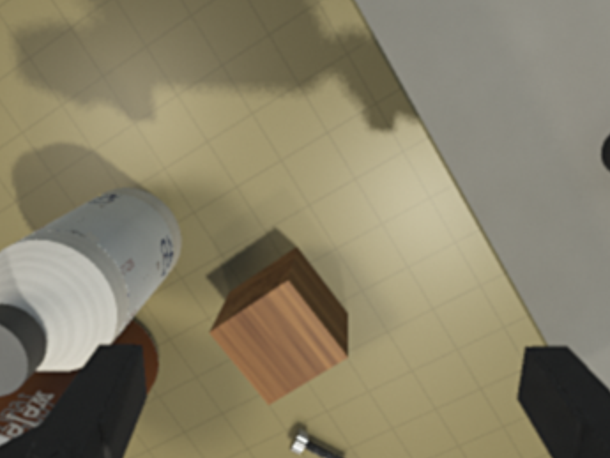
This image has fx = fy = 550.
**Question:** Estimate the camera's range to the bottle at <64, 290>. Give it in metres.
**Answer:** The bottle at <64, 290> sits about 0.215m away.

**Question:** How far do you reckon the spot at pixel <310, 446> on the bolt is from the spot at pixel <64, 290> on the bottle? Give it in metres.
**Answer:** ~0.196m

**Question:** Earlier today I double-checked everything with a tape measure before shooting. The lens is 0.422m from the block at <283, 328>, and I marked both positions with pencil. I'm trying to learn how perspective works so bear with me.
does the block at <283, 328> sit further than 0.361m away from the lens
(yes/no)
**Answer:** yes

